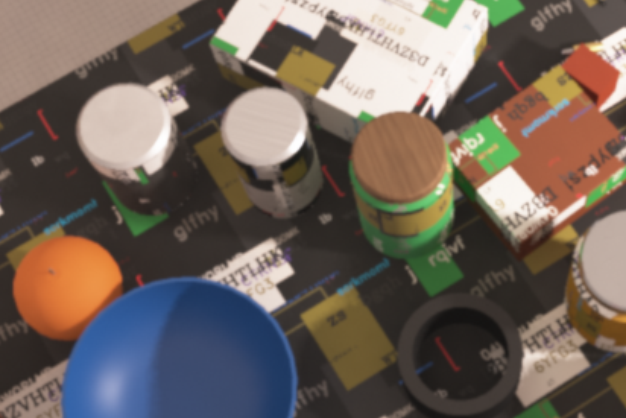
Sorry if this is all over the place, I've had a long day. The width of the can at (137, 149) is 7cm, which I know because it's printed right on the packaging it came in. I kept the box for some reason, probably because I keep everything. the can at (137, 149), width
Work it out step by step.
Actual span = 7.0 cm, as given
No estimate is needed, so the answer is 7.0 cm.
